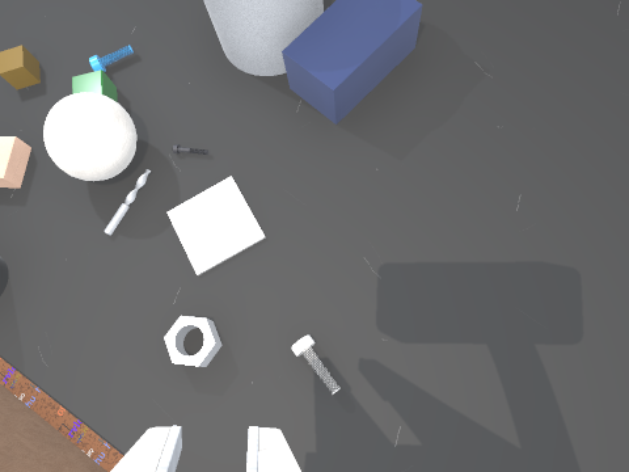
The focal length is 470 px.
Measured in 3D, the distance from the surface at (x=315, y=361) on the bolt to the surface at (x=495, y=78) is 25.1 centimeters.
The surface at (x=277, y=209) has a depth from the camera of 35.2 centimeters.
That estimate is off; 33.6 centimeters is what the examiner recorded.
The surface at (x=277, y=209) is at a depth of 33.6 centimeters.
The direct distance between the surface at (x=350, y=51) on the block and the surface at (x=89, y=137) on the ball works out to 18.4 centimeters.
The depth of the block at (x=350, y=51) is 31.8 centimeters.
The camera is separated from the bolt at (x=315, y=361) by 29.4 centimeters.
